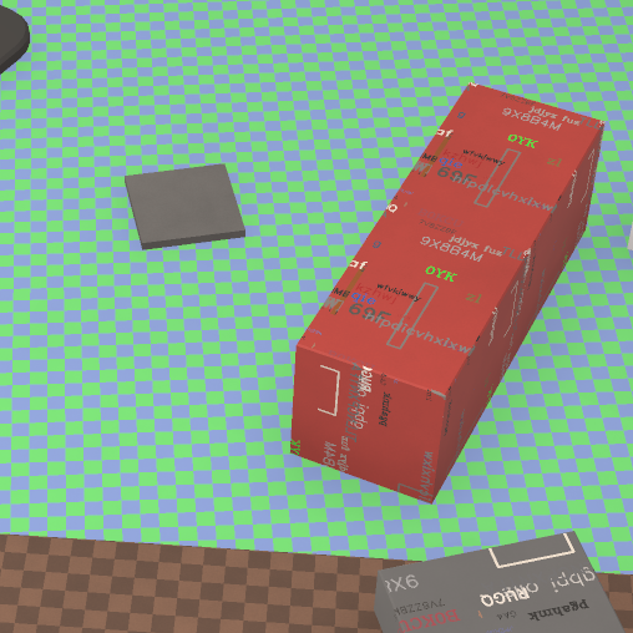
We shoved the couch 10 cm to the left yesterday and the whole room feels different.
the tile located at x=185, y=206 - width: 5 cm
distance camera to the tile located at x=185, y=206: 108 cm
